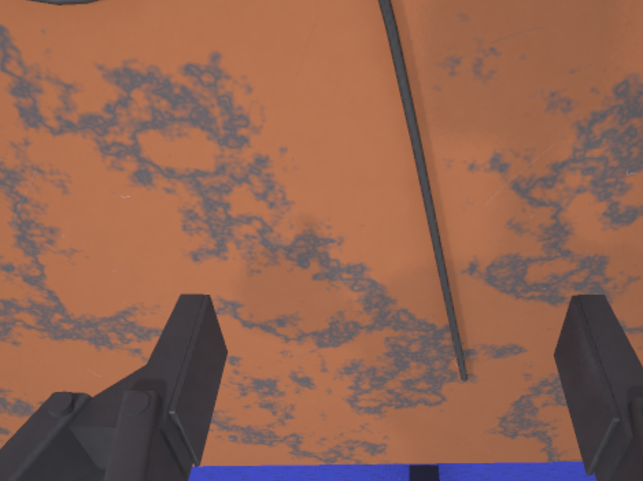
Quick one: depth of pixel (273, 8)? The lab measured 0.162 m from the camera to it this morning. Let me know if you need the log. 0.162 m
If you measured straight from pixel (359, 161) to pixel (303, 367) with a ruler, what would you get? 0.13 m
